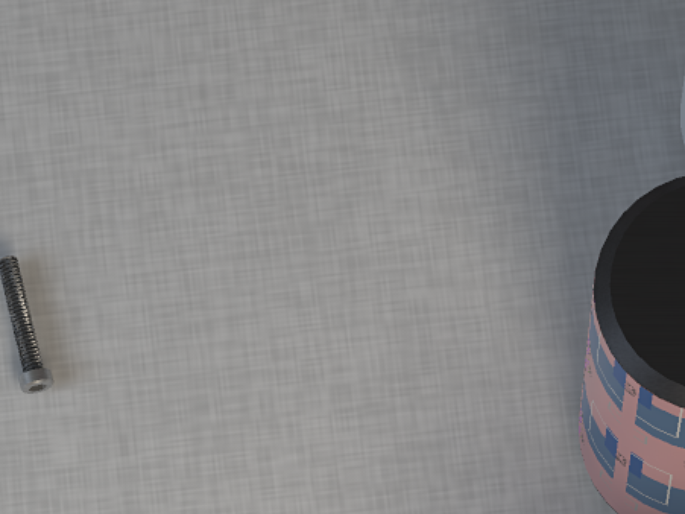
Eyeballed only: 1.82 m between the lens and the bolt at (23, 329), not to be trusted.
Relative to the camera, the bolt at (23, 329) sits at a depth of 1.62 m.
